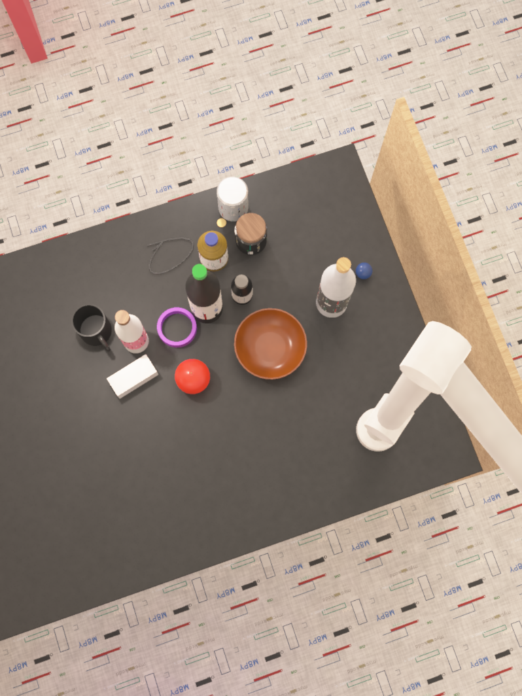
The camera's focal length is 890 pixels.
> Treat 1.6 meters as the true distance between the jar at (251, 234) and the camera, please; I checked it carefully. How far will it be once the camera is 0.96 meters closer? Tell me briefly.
Going by the figure you gave, it's 0.64 meters.
